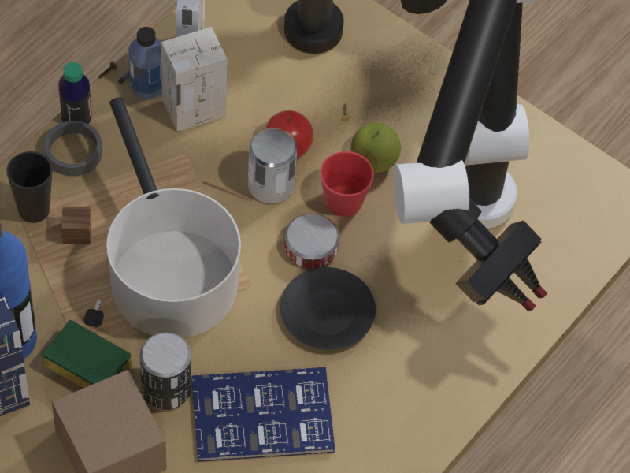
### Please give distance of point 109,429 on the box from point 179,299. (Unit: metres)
0.22

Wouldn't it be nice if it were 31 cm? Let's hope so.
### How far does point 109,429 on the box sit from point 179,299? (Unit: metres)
0.22

